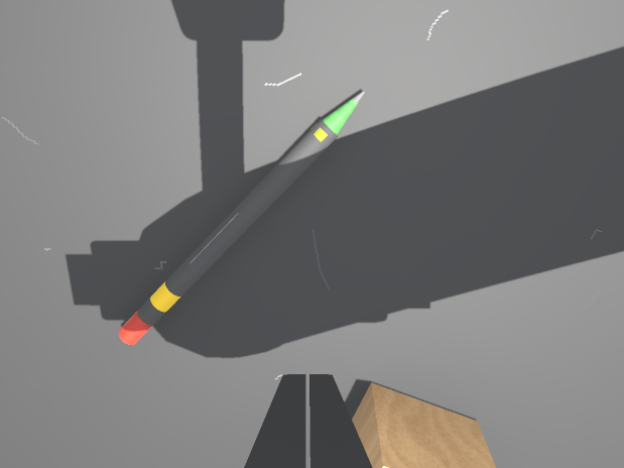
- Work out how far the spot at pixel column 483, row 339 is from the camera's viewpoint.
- 0.222 m
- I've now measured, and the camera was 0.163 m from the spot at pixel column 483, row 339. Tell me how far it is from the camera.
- 0.163 m
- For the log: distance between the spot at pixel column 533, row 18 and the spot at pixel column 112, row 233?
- 0.123 m
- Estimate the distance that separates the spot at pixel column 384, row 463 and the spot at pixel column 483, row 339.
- 0.049 m
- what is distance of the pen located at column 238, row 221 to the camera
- 0.145 m
